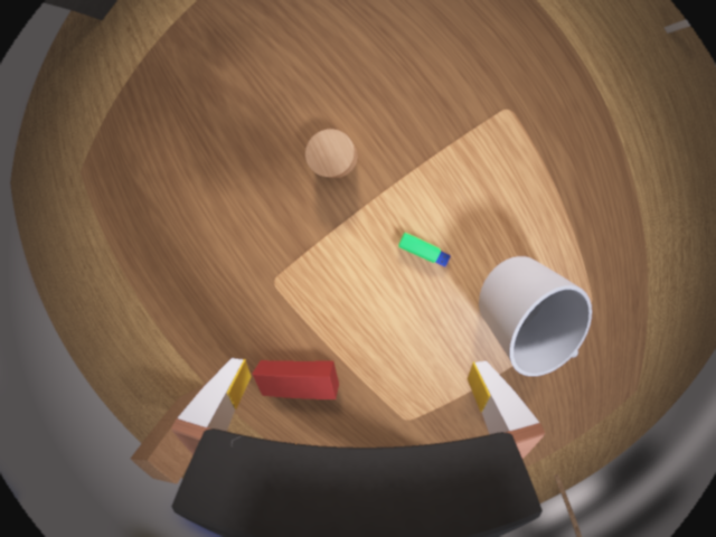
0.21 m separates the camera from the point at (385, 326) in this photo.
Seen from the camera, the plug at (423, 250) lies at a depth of 0.179 m.
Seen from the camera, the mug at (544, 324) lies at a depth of 0.175 m.
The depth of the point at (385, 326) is 0.21 m.
